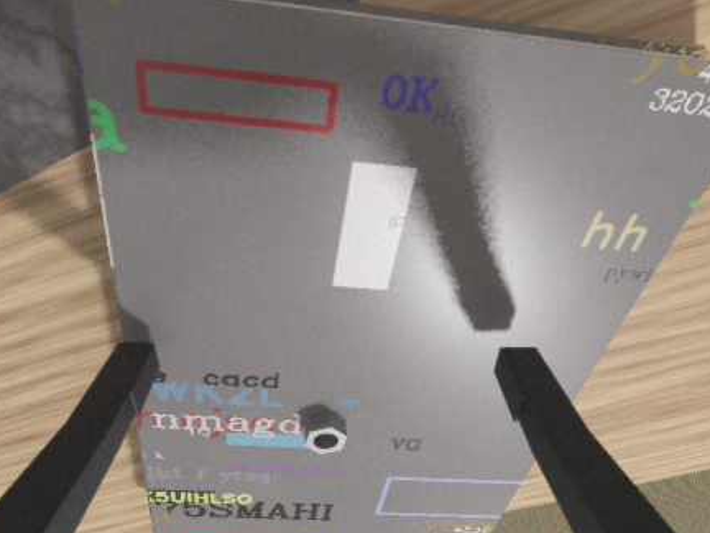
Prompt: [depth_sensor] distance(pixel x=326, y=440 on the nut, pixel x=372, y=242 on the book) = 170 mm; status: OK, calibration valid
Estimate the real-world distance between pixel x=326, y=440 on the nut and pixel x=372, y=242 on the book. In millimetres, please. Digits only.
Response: 170

